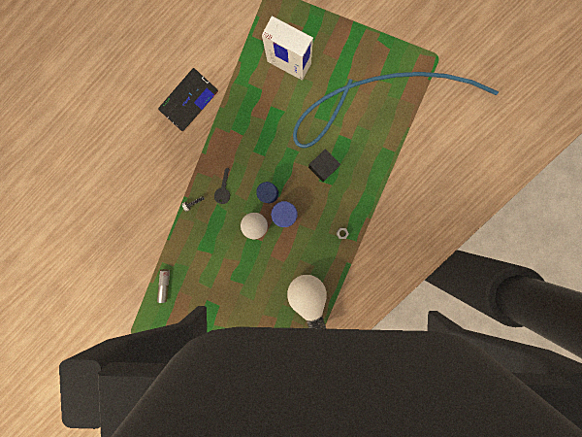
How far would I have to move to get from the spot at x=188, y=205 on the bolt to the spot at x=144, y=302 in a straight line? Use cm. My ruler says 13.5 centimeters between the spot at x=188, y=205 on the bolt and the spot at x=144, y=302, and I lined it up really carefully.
13.5 centimeters

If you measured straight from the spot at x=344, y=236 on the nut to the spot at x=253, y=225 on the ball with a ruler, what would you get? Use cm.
Around 10.7 centimeters

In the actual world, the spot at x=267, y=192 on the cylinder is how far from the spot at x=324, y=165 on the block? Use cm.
Around 7 centimeters

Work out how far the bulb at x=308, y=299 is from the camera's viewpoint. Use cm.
Around 29 centimeters

